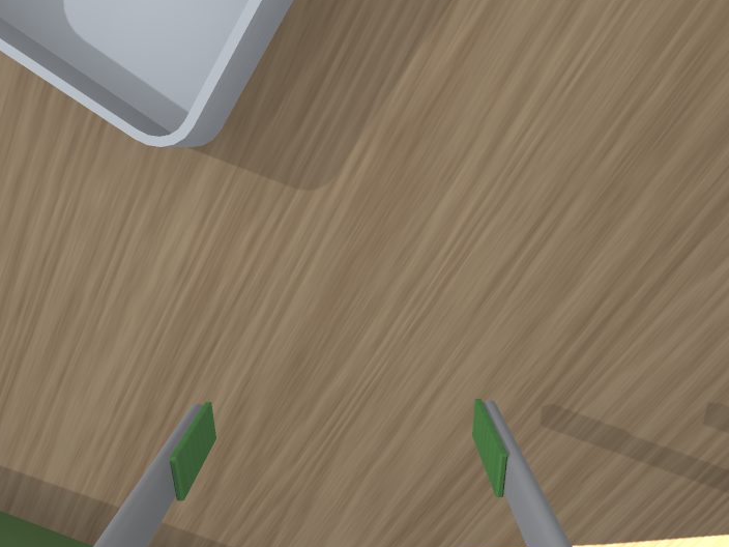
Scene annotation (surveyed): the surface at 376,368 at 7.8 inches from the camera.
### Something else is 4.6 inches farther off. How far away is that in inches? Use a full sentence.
Going by the figure you gave, it's 12.4 inches.

